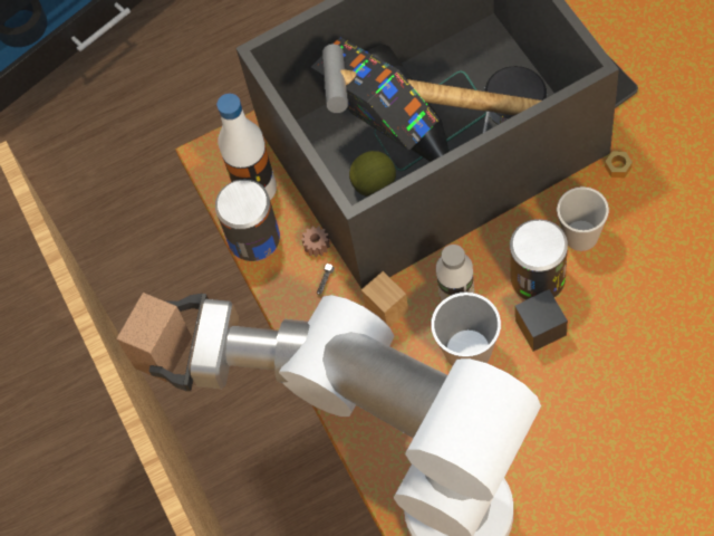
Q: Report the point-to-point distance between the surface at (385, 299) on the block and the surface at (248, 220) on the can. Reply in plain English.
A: Somewhere around 0.21 m.
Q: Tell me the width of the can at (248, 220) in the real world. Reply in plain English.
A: Around 0.07 m across.
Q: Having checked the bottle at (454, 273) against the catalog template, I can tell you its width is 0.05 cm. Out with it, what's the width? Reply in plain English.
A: Roughly 0.05 m. The 0.05 cm figure must have the wrong number or unit.
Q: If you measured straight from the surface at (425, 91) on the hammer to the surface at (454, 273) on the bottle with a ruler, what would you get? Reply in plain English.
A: Roughly 0.24 m in a straight line.
